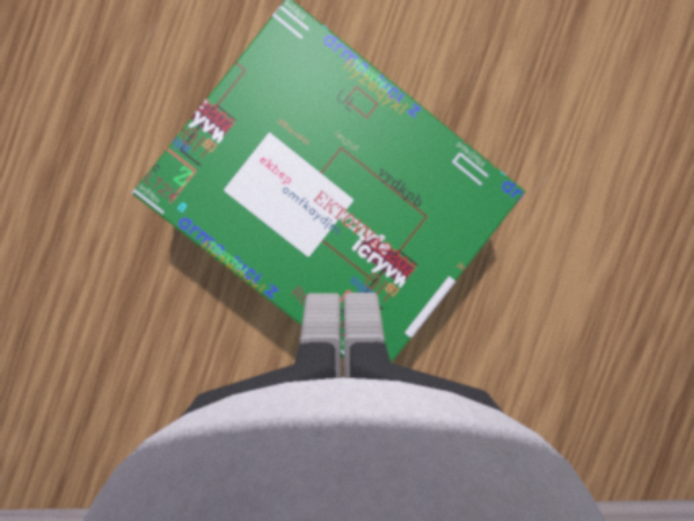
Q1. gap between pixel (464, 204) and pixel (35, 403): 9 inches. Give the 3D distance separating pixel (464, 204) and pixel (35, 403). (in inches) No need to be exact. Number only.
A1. 9

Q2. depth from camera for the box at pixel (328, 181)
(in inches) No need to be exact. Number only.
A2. 7

